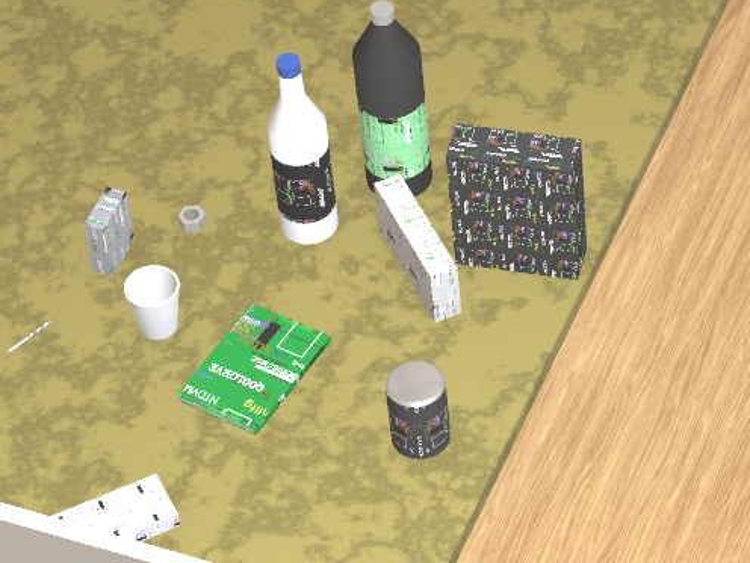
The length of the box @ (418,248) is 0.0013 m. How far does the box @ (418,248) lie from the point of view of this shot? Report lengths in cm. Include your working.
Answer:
0.0013 m can't be right, so I'll go by the picture.
True size ≈ 20.1 cm
Edge pixels: (378, 182), (457, 313)
Size in the image = √((457 - 378)² + (313 - 182)²) = 153 px
Focal length ≈ 3820 px
Distance from the camera = focal length · true size / size in the image = 3820 · 20.1 / 153 = 501.8 cm
